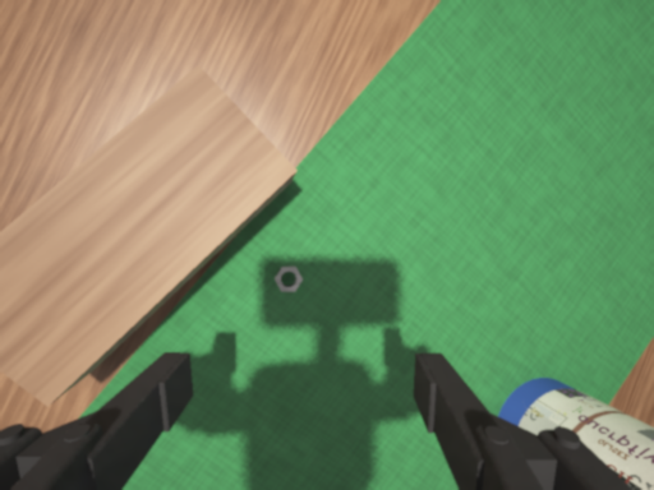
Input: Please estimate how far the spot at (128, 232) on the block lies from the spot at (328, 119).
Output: It comes to 5 inches.
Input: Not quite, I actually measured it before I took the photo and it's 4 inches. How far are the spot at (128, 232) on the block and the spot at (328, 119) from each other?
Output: It's 4 inches, as stated.
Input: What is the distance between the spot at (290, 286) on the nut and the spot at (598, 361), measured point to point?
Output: I get 8 inches.
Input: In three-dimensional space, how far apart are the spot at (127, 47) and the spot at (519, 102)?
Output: 8 inches
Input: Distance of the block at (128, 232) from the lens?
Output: The camera is 4 inches from the block at (128, 232).
